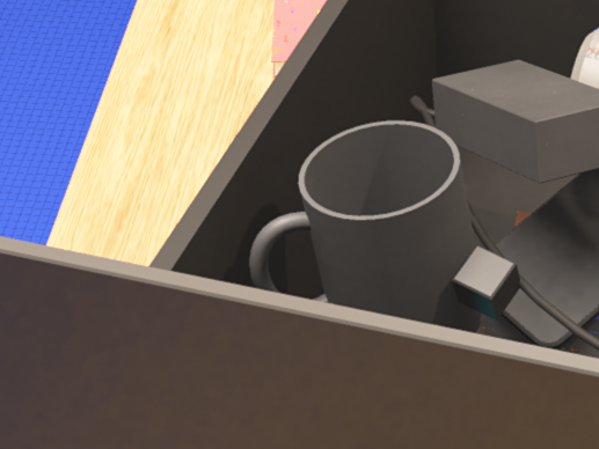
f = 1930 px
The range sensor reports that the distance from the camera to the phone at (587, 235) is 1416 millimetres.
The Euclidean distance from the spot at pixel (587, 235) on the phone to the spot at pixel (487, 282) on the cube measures 195 millimetres.
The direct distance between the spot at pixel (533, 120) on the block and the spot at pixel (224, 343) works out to 474 millimetres.
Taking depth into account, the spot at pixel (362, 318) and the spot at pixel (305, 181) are 446 millimetres apart.
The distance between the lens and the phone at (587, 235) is 1416 millimetres.
